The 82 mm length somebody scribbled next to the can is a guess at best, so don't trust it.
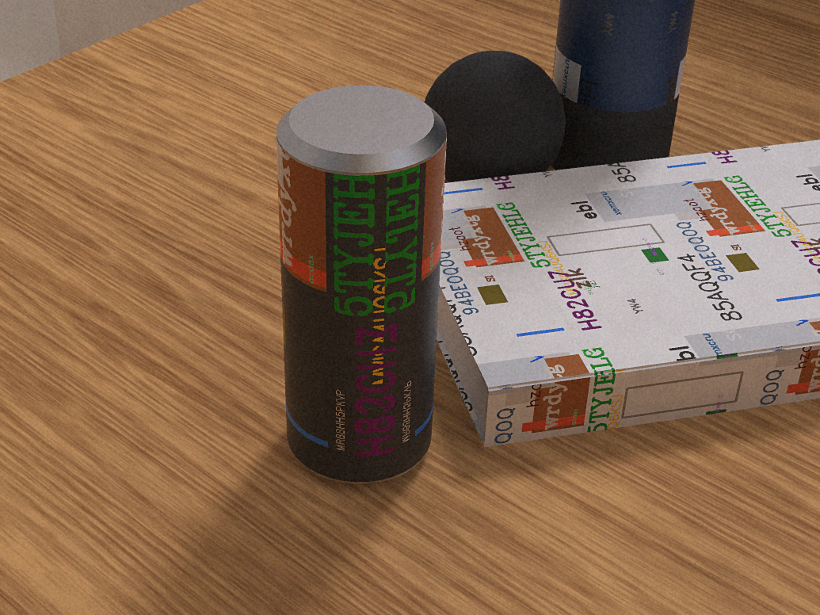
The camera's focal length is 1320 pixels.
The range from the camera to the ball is 582 mm.
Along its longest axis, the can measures 138 mm.
